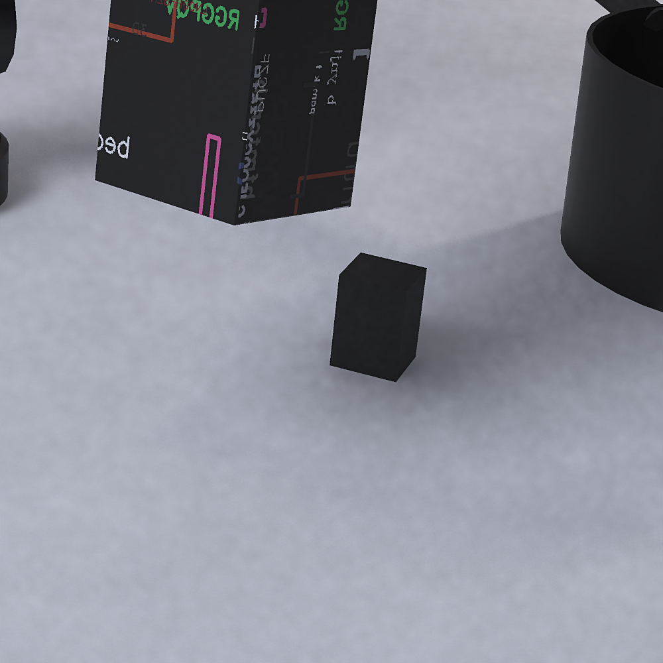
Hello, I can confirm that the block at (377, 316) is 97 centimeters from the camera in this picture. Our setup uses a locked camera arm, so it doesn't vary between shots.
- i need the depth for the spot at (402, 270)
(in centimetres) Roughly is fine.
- 98 centimeters
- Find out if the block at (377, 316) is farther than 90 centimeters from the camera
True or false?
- true
